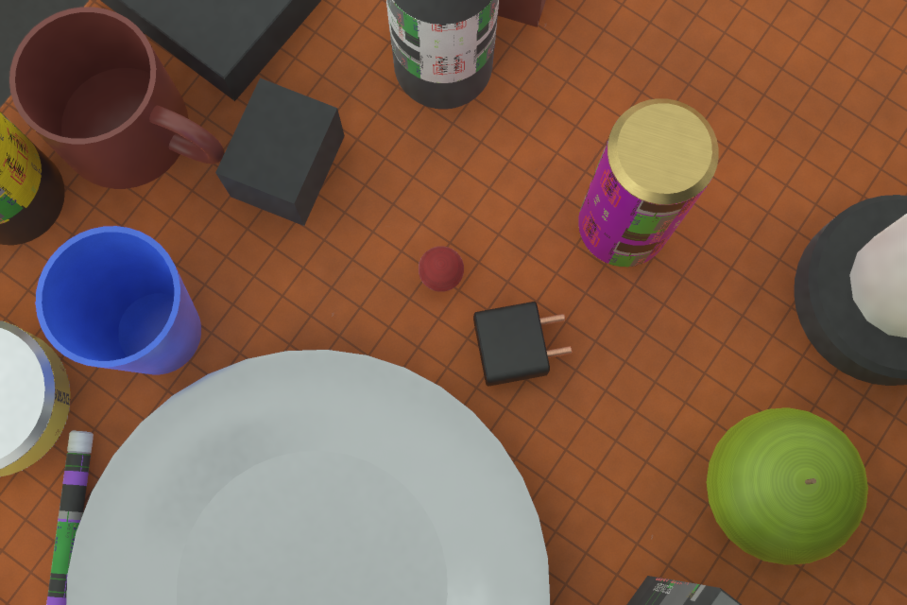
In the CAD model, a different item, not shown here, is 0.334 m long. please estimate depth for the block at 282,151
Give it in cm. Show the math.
Physical span ~ 6.0 cm
Edges: (235, 130), (328, 172)
Span in the image = sqrt((328 - 235)**2 + (172 - 130)**2) = 102 px
Focal length ~ 1150 px
Distance from the camera = focal length * physical span / span in the image = 1150 * 6.0 / 102 = 67.6 cm
